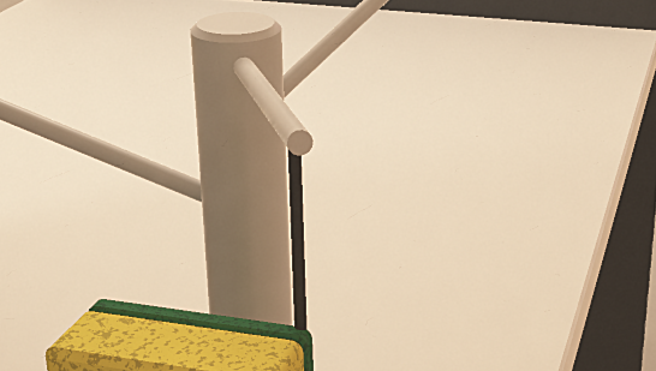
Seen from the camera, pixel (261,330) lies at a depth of 329 mm.
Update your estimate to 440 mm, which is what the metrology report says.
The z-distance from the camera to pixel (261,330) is 440 mm.
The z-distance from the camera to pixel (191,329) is 442 mm.
